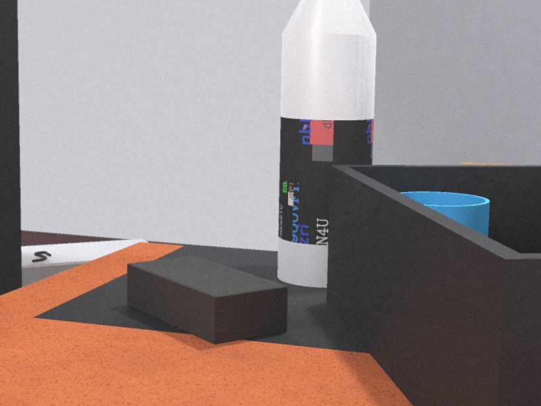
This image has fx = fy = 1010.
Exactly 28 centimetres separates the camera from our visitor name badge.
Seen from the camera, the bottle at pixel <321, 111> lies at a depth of 91.6 centimetres.
